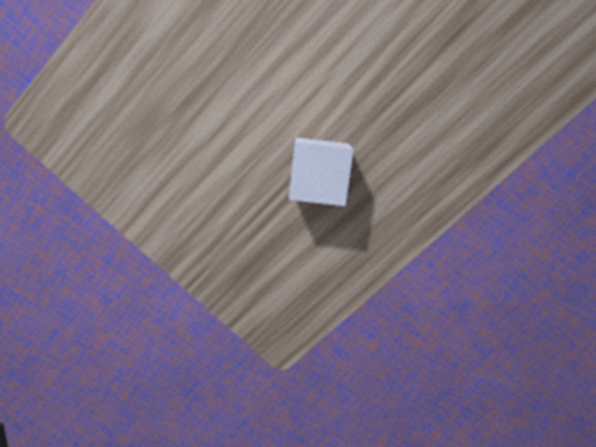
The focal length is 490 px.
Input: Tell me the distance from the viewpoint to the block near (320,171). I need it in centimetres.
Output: 24
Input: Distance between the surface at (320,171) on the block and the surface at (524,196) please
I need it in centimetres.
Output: 12
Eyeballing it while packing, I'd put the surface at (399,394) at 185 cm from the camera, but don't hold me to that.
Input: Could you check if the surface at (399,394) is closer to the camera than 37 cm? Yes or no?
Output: yes
